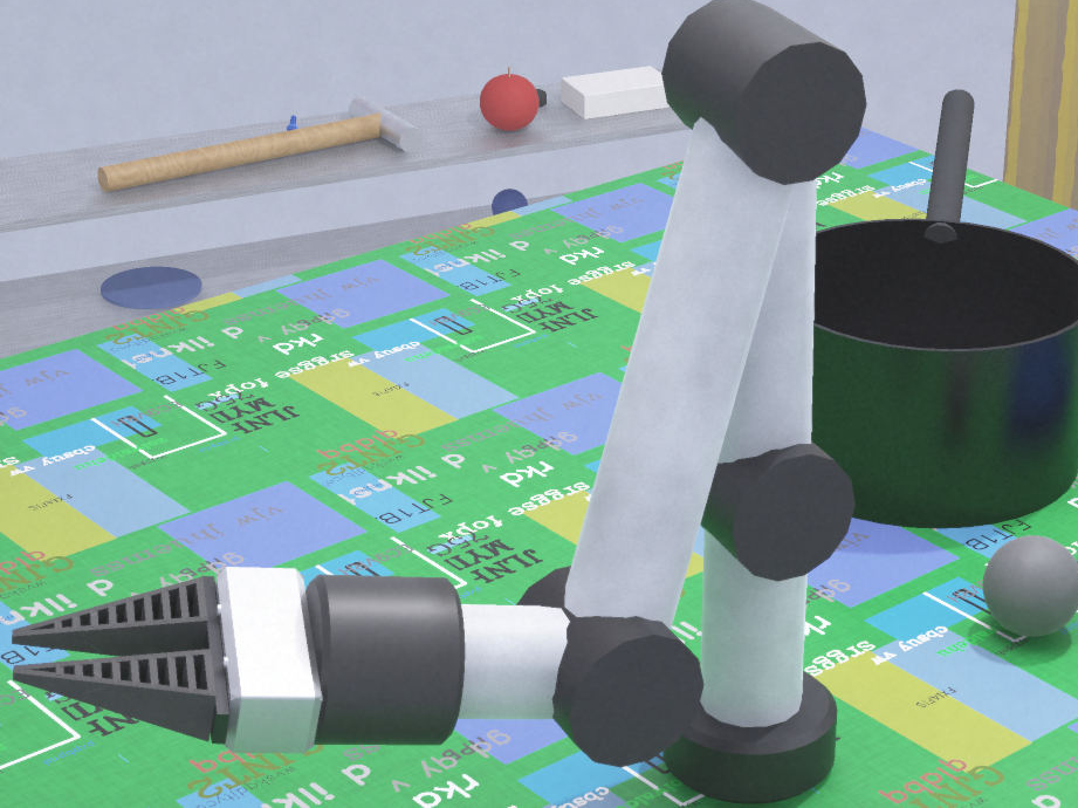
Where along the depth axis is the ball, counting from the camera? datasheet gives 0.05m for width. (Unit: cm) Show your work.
True size = 5.0 cm, as given
Opposite edges: (997, 621), (1068, 550)
Size in pixels = sqrt((1068 - 997)^2 + (621 - 550)^2) = 100 px
Focal length ≈ 2740 px
Depth = focal length * true size / size in pixels = 2740 * 5.0 / 100 = 137.0 cm
